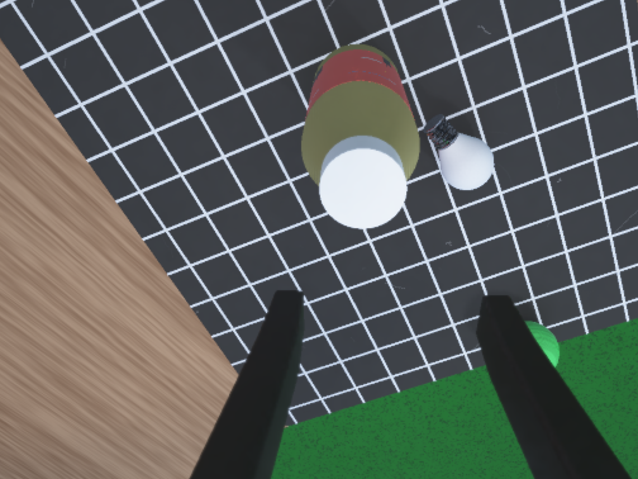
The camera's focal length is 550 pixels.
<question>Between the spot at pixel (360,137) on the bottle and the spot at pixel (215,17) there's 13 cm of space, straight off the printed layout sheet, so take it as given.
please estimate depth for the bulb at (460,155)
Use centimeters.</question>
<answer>26.8 cm</answer>
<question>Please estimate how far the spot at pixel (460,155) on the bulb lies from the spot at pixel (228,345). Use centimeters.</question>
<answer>19.5 cm</answer>
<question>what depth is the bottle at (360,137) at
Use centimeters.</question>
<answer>17.6 cm</answer>
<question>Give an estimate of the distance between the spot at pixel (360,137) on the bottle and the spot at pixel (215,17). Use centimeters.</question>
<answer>13 cm</answer>
